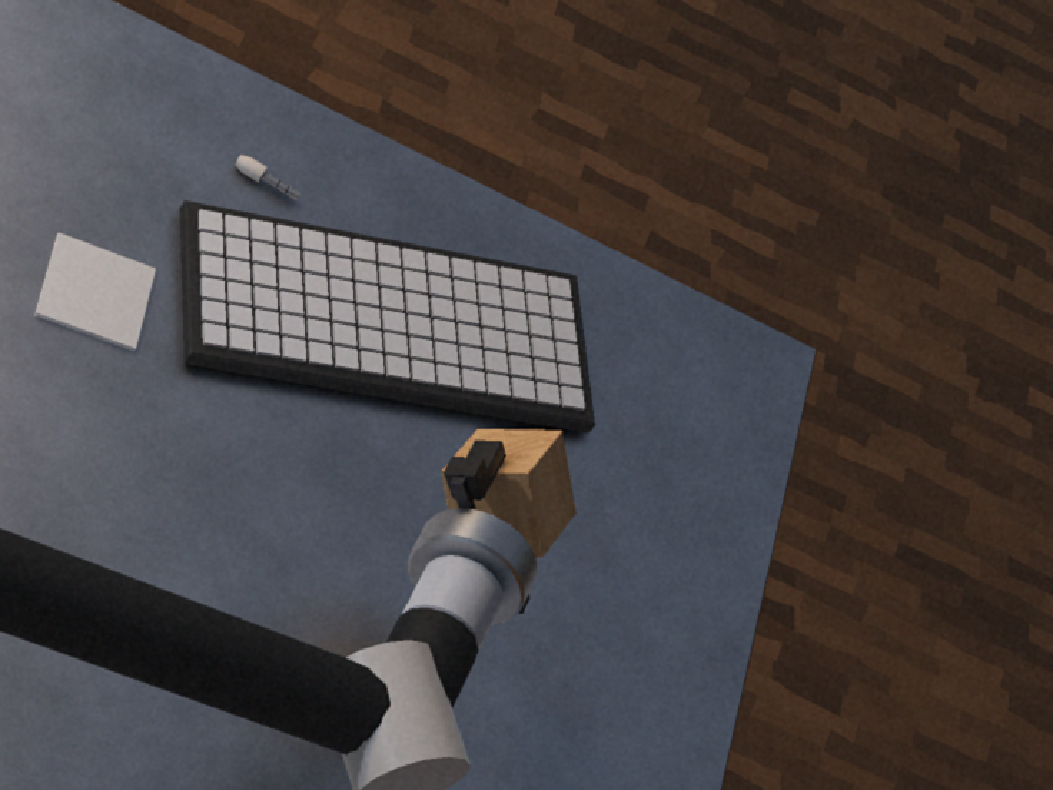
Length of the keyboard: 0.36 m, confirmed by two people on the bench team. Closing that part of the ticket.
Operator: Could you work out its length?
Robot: 0.36 m.
